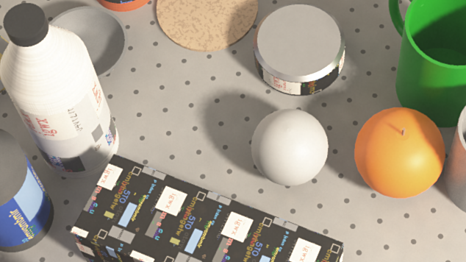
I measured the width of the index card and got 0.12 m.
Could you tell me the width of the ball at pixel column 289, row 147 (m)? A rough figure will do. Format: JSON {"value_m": 0.06}
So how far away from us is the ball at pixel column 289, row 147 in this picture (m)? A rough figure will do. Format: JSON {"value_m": 0.85}
